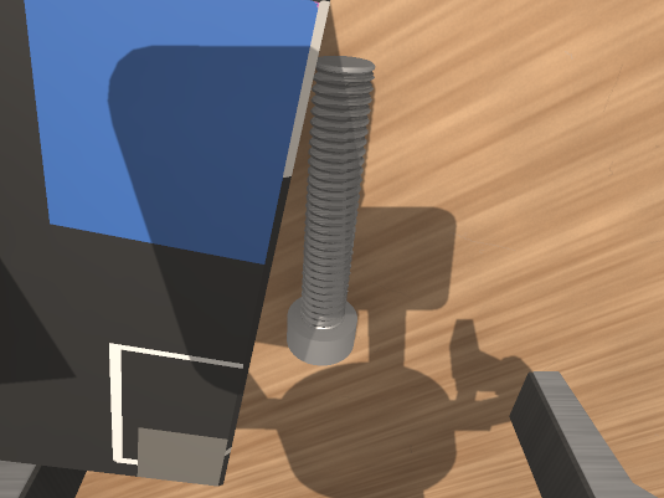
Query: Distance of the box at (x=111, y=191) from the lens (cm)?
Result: 4.1
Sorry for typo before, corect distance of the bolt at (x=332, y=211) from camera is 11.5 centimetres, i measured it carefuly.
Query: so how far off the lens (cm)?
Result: 11.5
